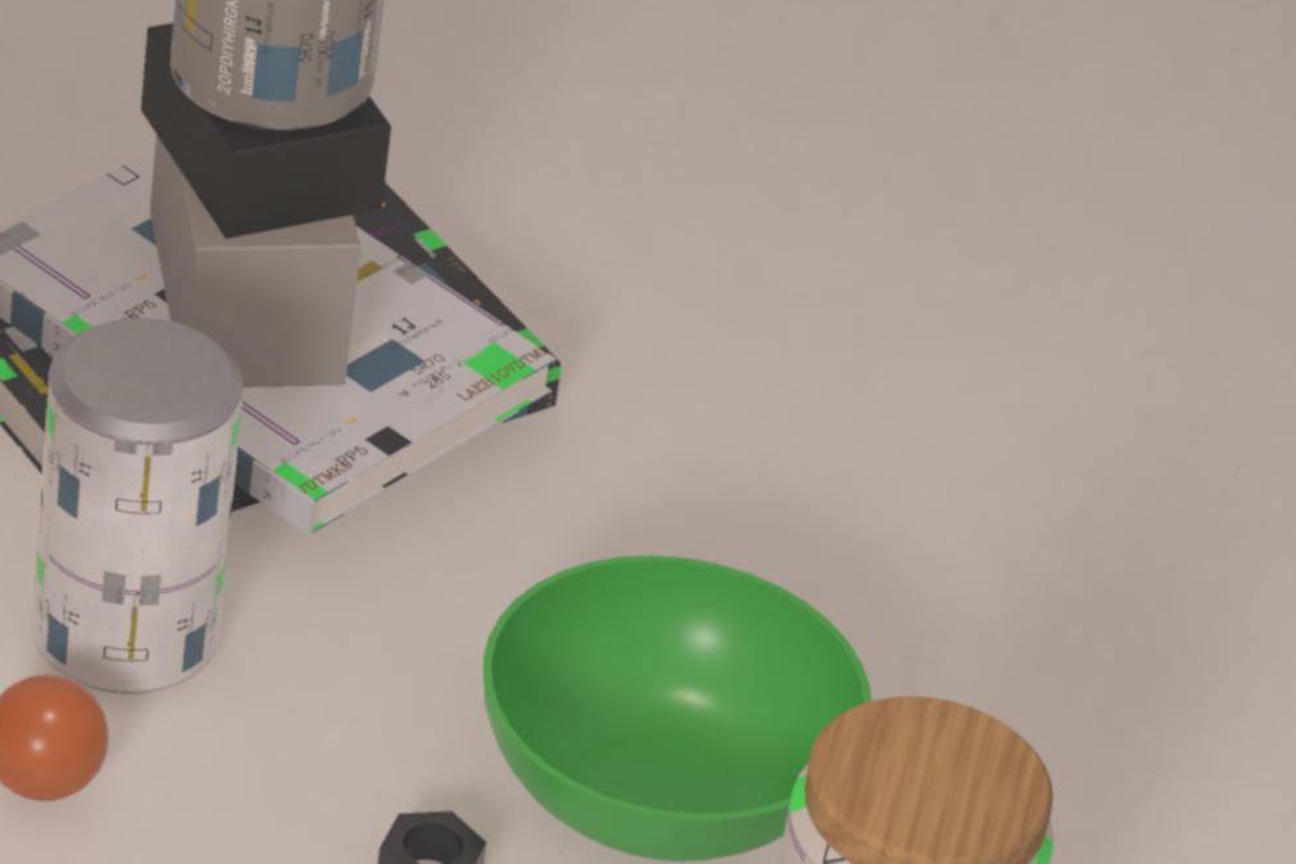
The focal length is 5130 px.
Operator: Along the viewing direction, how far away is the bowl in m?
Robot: I'd estimate 1.82 m.
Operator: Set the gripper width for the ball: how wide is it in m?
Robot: Around 0.04 m across.
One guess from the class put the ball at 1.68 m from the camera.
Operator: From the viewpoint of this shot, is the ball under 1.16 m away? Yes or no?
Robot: no
